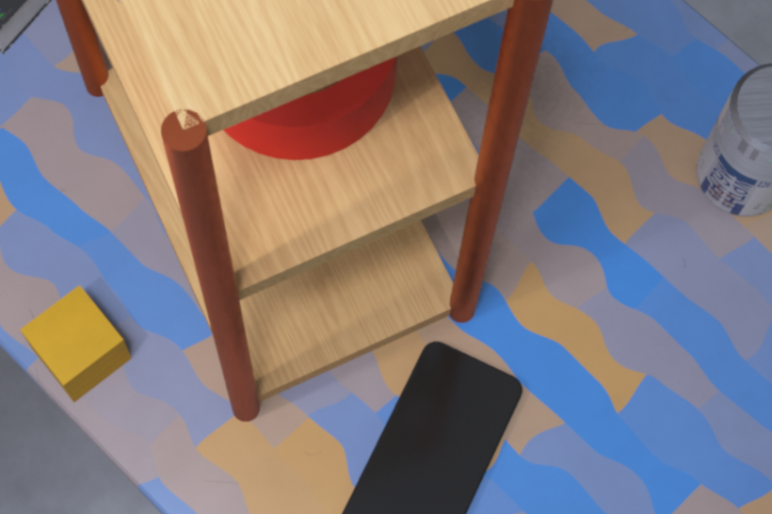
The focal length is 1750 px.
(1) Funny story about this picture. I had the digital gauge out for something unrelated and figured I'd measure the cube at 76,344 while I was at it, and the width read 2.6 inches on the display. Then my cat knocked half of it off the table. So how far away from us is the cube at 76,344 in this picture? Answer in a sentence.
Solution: The cube at 76,344 sits 60.8 inches from the camera.
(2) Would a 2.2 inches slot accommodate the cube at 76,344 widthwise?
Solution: No
